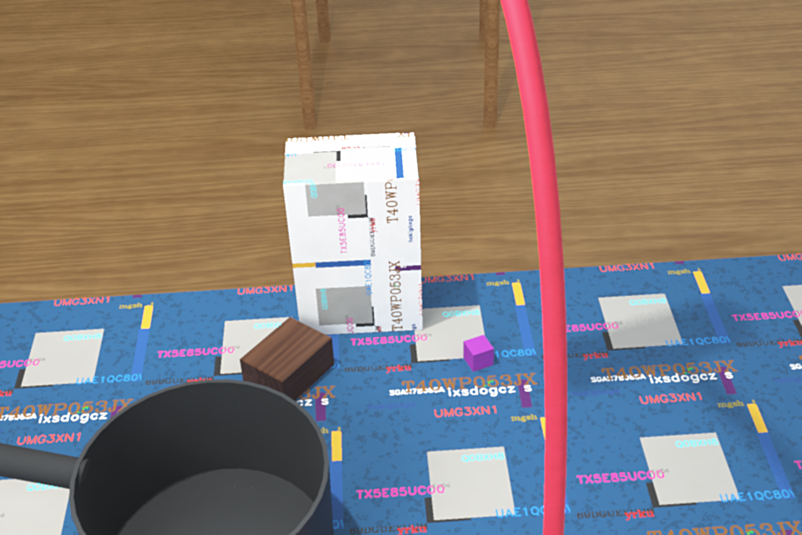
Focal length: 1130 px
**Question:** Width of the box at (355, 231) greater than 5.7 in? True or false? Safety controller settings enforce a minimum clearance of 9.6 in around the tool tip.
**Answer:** false

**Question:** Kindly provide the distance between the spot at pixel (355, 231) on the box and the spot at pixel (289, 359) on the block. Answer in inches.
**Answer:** approximately 4.6 in

